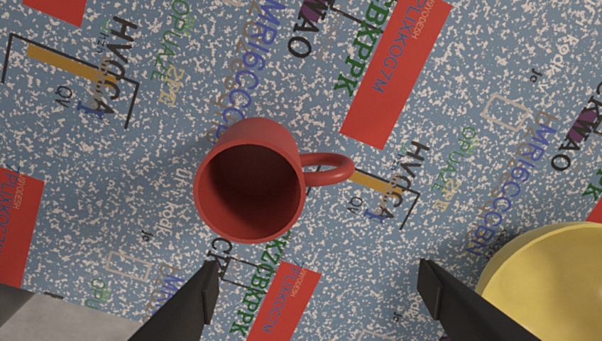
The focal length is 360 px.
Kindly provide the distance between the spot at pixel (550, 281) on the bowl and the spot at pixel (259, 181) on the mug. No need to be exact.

about 29 centimetres

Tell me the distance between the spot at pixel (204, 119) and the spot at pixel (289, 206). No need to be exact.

about 10 centimetres

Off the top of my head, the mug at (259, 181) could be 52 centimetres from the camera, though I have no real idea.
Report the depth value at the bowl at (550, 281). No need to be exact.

about 34 centimetres

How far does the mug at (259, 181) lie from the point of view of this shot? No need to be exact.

about 29 centimetres

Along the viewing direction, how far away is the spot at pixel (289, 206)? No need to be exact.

about 25 centimetres

